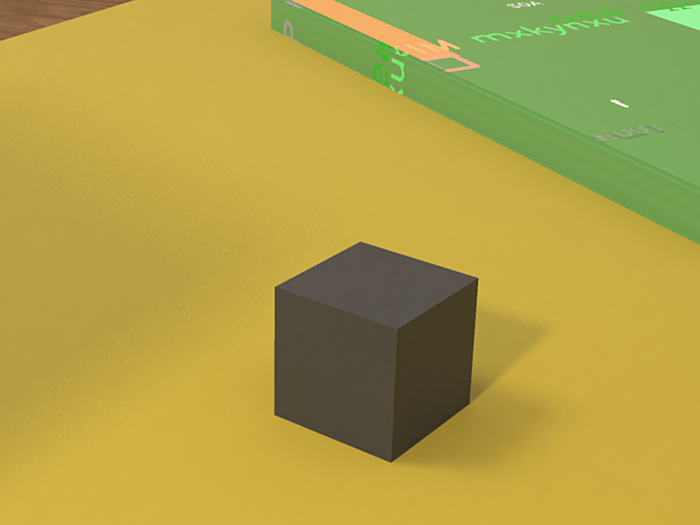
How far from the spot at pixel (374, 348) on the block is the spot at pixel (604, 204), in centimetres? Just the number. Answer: 12.2
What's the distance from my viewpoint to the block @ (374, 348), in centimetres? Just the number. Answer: 20.8
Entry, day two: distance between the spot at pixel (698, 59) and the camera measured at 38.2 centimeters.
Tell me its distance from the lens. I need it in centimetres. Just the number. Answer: 38.2
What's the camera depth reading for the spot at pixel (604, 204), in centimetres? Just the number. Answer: 31.4
